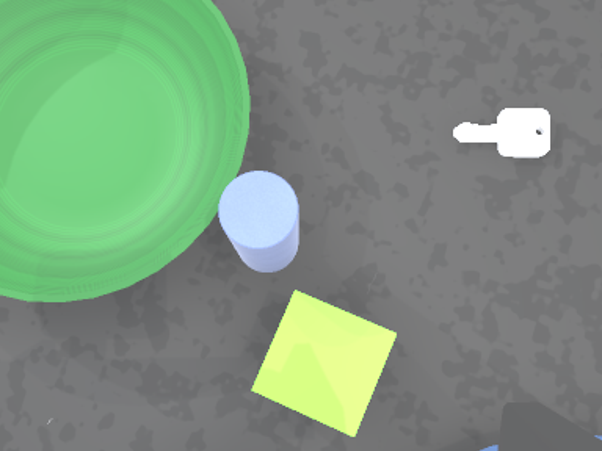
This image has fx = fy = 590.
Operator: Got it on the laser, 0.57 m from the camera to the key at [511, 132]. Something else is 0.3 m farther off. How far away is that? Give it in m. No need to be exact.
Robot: 0.87 m
